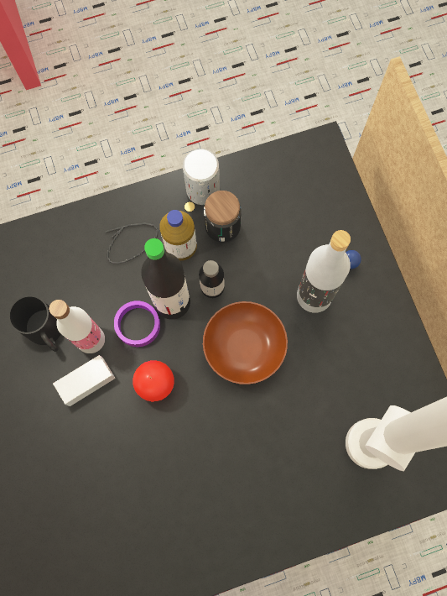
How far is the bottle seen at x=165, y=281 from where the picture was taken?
approx. 39.8 inches

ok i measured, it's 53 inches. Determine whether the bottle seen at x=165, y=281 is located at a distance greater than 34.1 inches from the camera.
yes

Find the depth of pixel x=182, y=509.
approx. 57.2 inches

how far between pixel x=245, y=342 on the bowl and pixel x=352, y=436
approx. 15 inches

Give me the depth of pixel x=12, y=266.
approx. 65.3 inches

